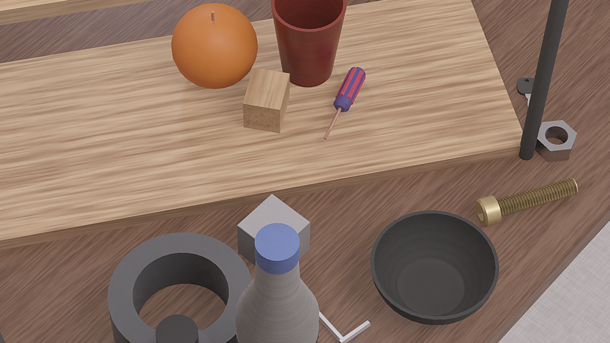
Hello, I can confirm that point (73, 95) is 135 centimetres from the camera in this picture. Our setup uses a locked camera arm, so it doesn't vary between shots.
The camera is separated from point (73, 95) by 135 centimetres.
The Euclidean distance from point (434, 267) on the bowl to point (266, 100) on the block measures 20 centimetres.
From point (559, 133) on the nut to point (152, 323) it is 40 centimetres.
